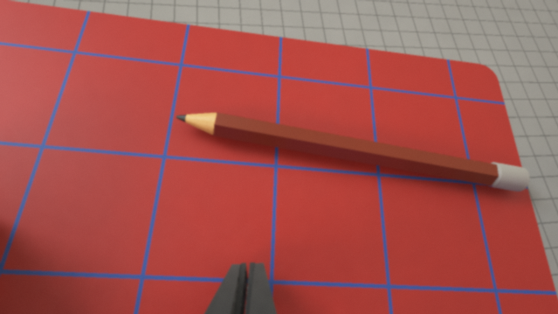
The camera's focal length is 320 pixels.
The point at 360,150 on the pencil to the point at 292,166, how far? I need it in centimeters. I get 2.6 cm.
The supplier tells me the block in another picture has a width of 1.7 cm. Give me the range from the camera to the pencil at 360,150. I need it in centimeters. That's 12.2 cm.
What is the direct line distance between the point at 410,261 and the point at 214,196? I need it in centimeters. Around 7.6 cm, point to point.
